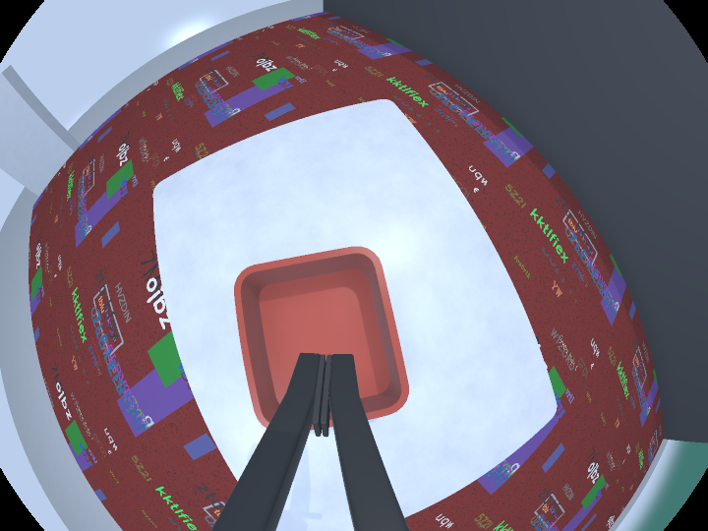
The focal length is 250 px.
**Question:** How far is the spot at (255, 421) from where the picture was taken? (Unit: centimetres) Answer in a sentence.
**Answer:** Along the camera's viewing axis, the spot at (255, 421) is 23.4 cm out.

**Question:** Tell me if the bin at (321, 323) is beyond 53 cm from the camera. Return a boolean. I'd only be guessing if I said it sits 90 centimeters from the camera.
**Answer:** False.

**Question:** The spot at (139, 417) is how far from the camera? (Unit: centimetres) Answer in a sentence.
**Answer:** Measured from the camera, the spot at (139, 417) is 21.5 cm away.

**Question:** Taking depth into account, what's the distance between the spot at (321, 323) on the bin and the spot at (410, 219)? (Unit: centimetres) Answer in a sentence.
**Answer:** The Euclidean distance from the spot at (321, 323) on the bin to the spot at (410, 219) measures 16.6 cm.

